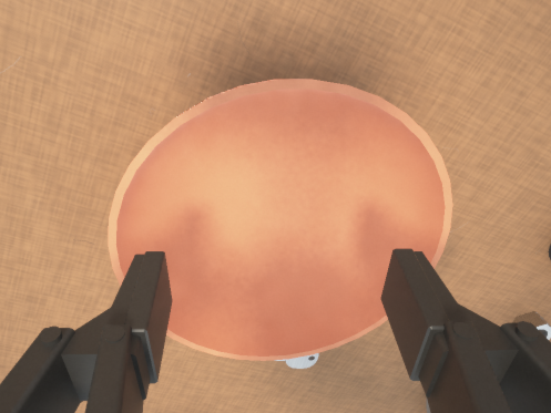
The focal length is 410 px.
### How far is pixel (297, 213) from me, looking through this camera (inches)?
7.8

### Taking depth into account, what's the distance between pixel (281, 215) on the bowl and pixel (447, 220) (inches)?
2.8

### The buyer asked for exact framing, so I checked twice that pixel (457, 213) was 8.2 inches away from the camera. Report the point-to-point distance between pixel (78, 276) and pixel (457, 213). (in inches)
7.4

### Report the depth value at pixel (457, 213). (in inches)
8.2

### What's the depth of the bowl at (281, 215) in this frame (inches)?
7.4

